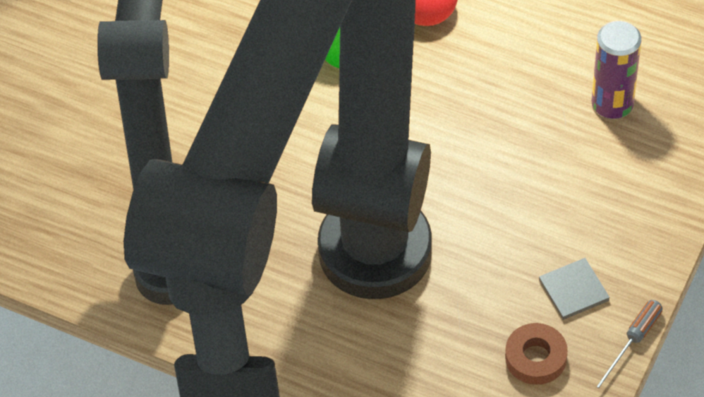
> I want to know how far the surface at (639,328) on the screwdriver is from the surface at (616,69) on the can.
The distance is about 1.1 ft.
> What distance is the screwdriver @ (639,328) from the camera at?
8.1 ft, roughly.
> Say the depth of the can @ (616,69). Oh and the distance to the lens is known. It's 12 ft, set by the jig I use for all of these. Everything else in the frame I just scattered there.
That's given as 12 ft.
